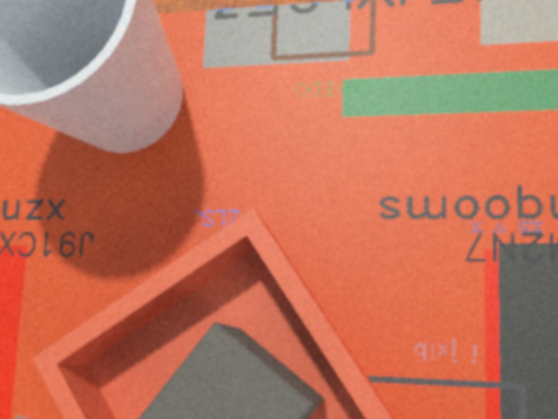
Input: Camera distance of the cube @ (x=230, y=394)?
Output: Roughly 20.2 centimetres
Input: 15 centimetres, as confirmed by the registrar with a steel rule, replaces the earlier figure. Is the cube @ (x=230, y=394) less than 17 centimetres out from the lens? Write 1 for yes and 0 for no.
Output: 1
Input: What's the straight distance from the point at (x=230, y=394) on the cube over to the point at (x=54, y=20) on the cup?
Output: Roughly 12.2 centimetres
